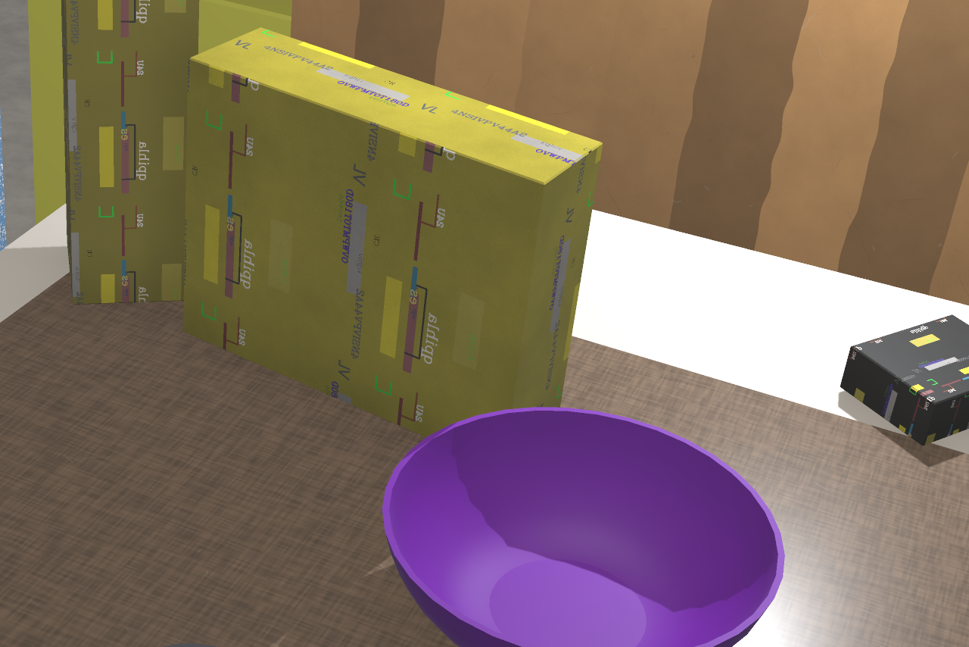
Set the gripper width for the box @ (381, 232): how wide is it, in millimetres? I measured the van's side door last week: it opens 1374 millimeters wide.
218 millimeters
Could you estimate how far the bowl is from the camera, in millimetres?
786 millimeters
